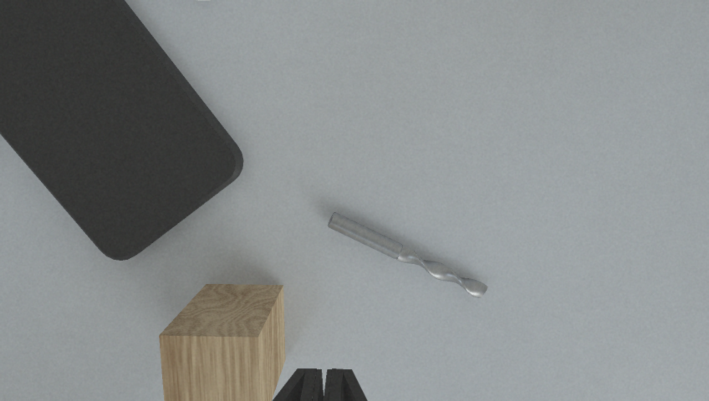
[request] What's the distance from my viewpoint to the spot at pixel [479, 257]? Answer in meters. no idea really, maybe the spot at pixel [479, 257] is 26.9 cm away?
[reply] 0.213m
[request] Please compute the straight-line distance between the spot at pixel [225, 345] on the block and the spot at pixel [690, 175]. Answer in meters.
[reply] 0.195m
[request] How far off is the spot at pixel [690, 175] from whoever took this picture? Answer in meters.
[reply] 0.203m
